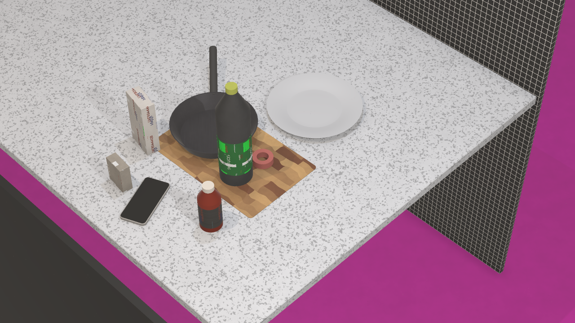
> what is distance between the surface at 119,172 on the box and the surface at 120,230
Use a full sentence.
A straight line from the surface at 119,172 on the box to the surface at 120,230 would be 0.15m long.
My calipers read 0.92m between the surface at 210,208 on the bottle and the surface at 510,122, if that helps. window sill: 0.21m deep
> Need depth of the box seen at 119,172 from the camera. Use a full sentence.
The camera is separated from the box seen at 119,172 by 2.7m.
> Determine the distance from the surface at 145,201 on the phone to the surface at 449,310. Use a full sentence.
The surface at 145,201 on the phone and the surface at 449,310 are 1.23m apart.
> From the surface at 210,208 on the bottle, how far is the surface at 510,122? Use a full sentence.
The straight-line distance between the surface at 210,208 on the bottle and the surface at 510,122 is 0.92m.
